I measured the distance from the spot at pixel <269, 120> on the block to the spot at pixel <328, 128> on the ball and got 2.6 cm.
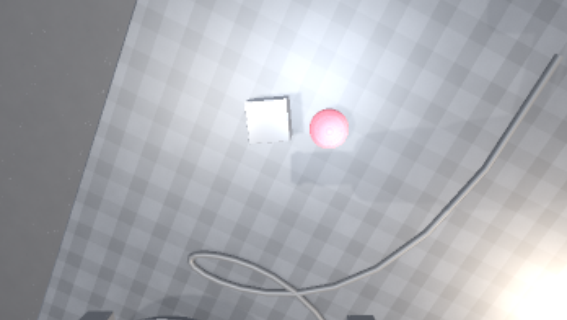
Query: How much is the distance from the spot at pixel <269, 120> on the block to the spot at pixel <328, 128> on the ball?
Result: 2.6 cm
